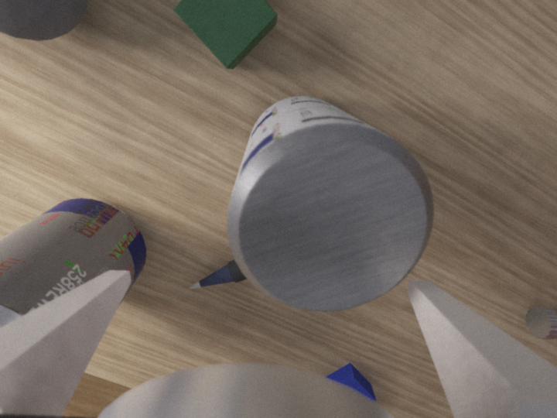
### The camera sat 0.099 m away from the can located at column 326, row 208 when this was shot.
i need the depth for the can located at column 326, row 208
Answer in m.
0.099

